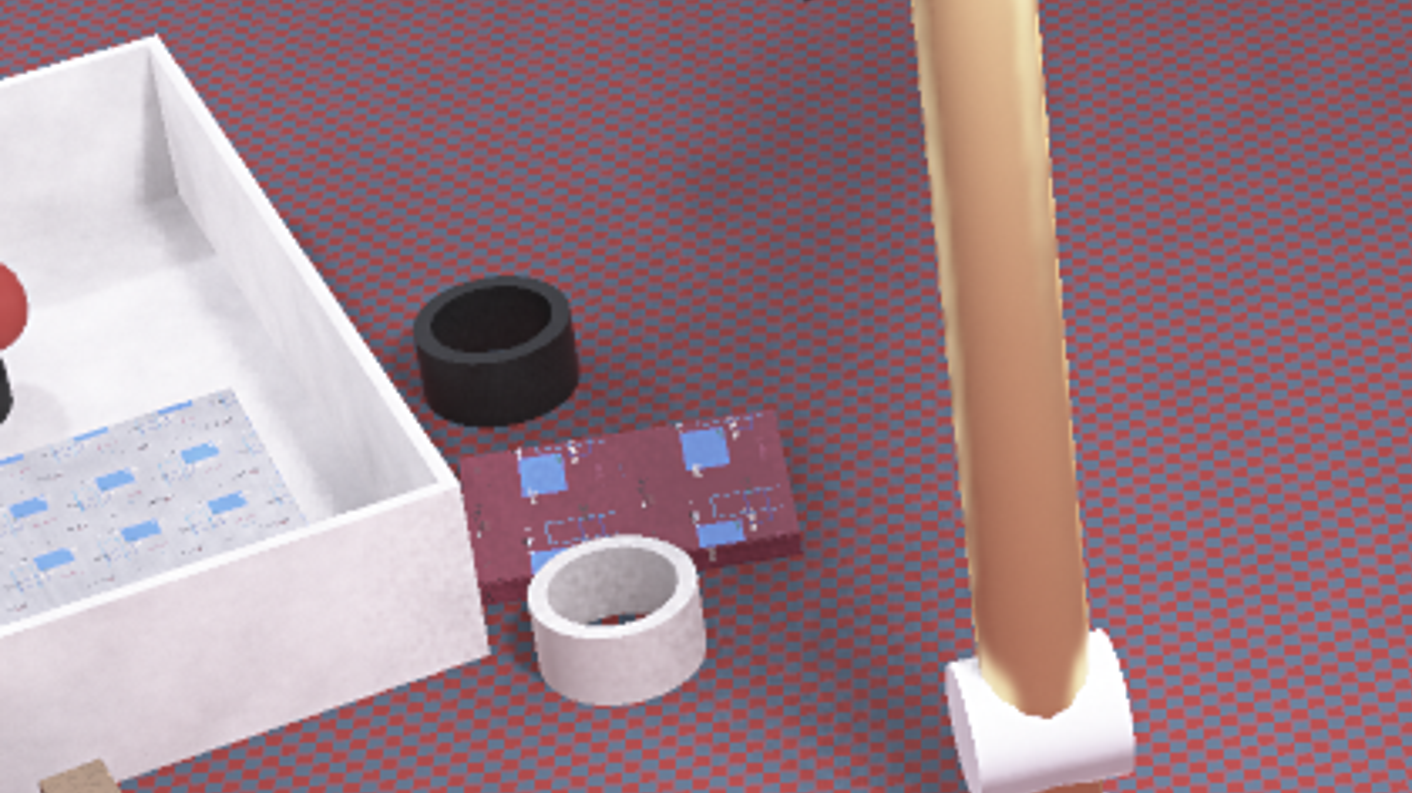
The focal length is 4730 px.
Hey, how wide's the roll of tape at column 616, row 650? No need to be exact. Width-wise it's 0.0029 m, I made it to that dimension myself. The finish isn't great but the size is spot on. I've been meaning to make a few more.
That 0.0029 m doesn't fit this picture. I'd estimate 0.1 m.
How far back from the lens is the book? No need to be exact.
approximately 2.8 m
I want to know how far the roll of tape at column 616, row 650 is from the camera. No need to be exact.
approximately 2.7 m
